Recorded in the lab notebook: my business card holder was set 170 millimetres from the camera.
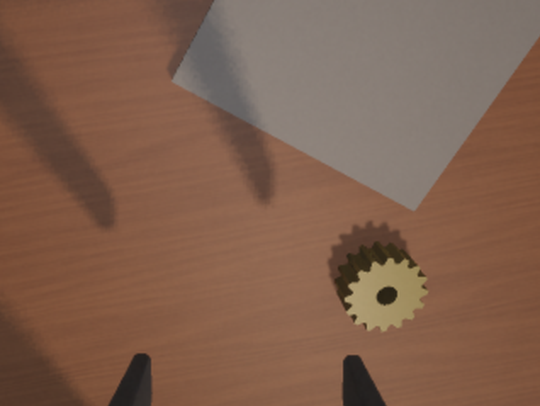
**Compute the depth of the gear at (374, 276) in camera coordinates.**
138 millimetres.

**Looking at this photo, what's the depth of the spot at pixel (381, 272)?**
138 millimetres.

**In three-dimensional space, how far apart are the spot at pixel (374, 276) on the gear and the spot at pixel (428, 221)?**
26 millimetres.

